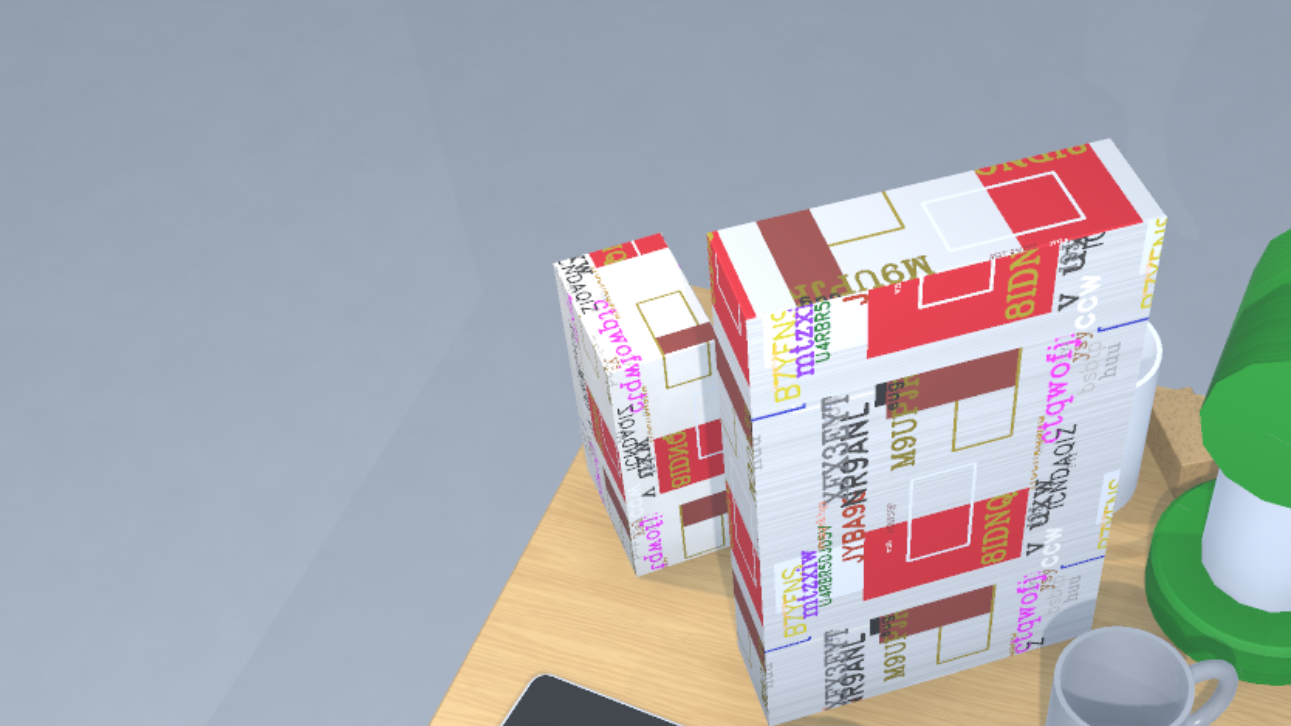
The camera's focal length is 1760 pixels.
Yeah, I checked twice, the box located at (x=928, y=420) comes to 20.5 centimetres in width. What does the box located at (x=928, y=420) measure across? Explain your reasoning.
Physical size: about 20.5 cm, as given
There's nothing to calculate: the width is 20.5 cm.
